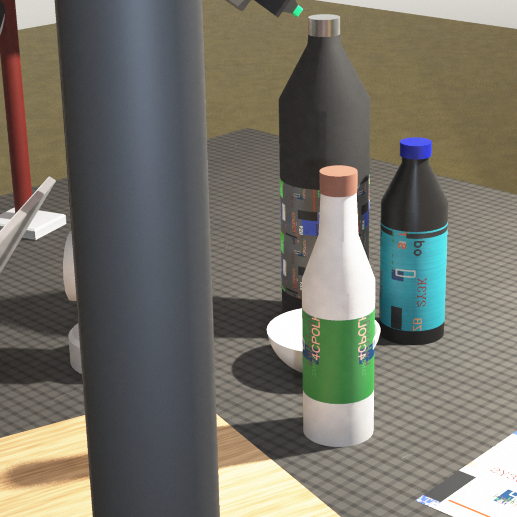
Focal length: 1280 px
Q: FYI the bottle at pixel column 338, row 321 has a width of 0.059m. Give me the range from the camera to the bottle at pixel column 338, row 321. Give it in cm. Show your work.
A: Real span: about 5.9 cm (as stated)
Edge pixels: (302, 306), (374, 306)
Span in pixels = 374 - 302 = 72 px
Depth = focal length * real span / span in pixels = 1280 * 5.9 / 72 = 104.9 cm
